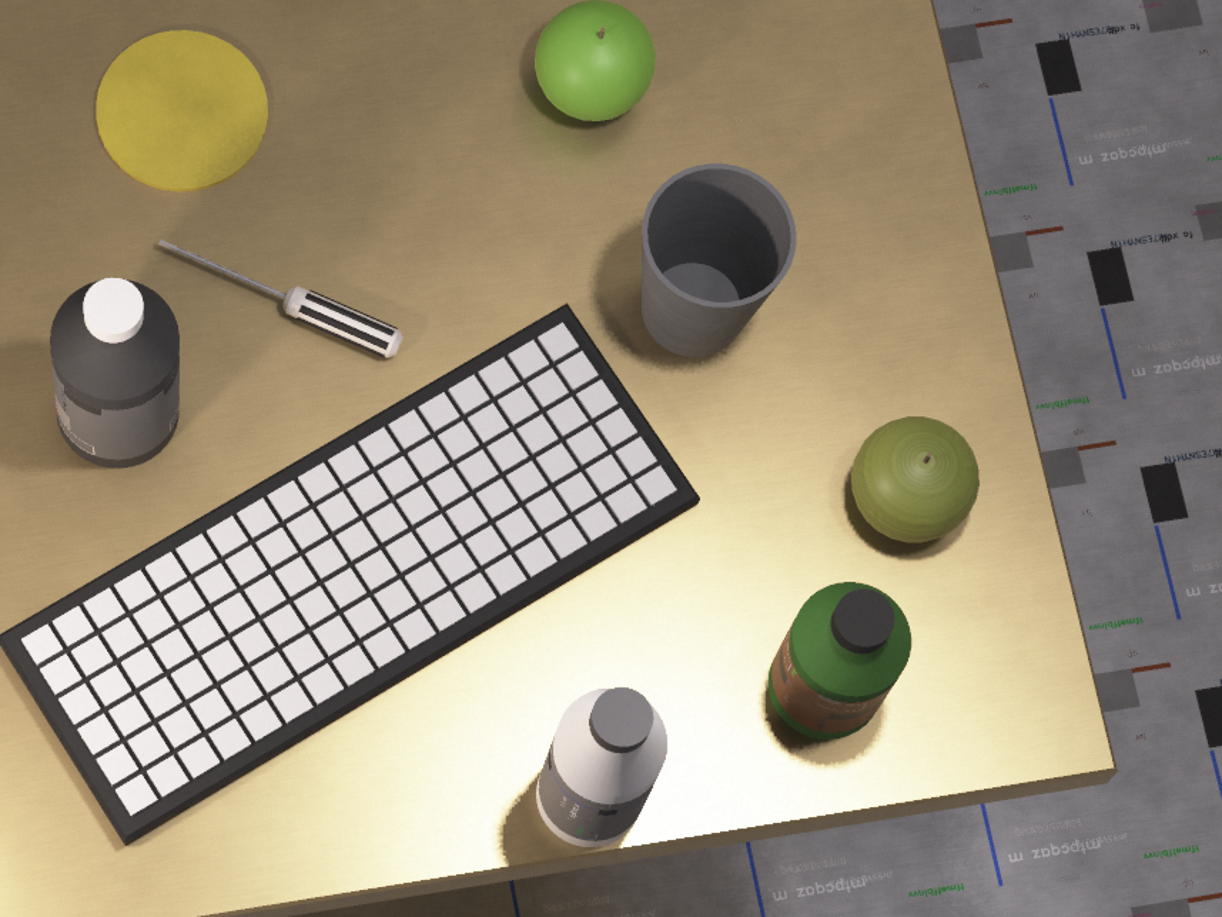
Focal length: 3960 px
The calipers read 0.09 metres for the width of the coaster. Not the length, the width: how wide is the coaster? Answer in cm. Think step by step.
Physical size = 9.0 cm, as given
There's nothing to calculate: the width is 9.0 cm.
